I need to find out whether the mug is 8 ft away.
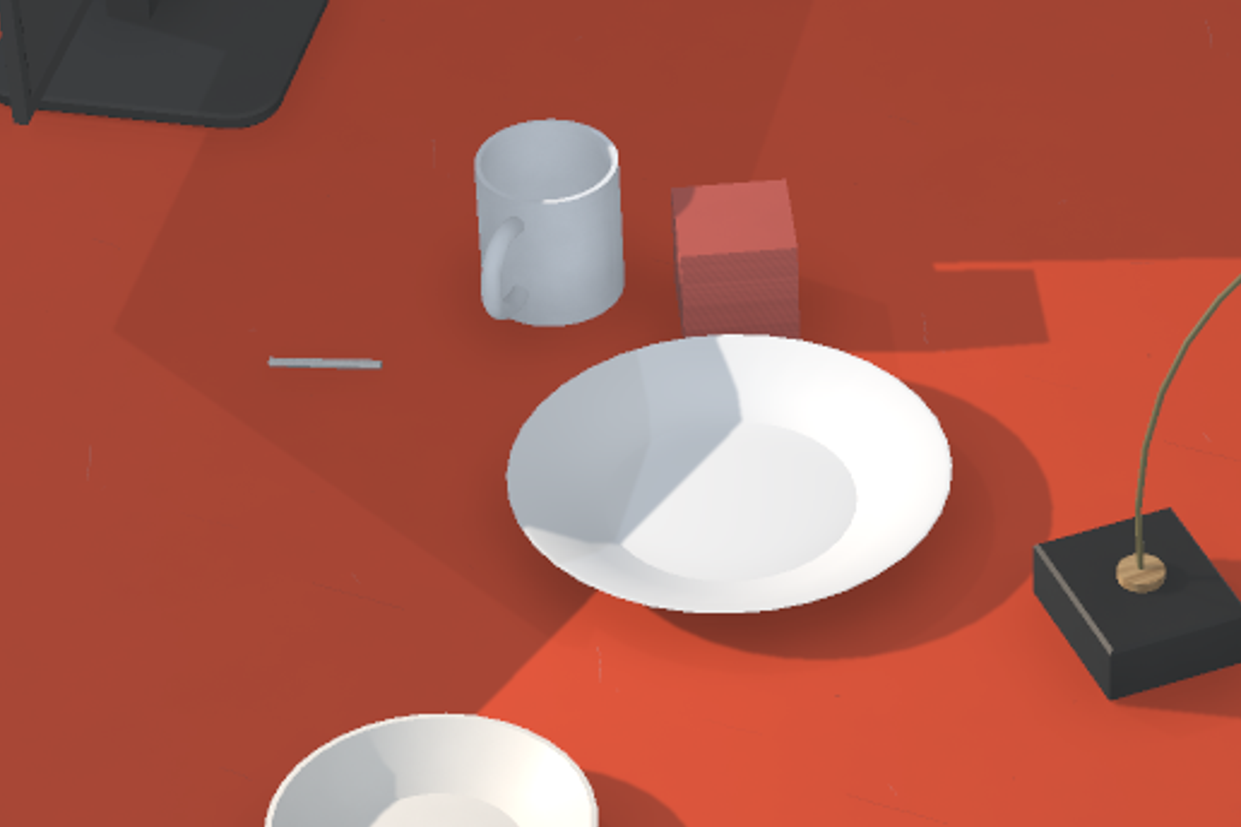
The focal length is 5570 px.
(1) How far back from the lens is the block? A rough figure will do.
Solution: 9 ft.
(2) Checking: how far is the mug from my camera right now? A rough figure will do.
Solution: 9 ft.
